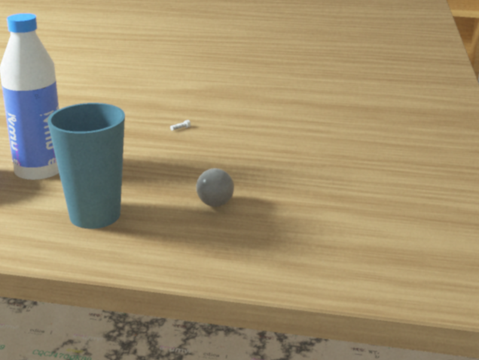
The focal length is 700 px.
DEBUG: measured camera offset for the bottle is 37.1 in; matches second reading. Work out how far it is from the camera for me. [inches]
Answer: 37.1 in
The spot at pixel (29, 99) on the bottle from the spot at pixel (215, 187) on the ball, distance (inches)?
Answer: 10.9 in
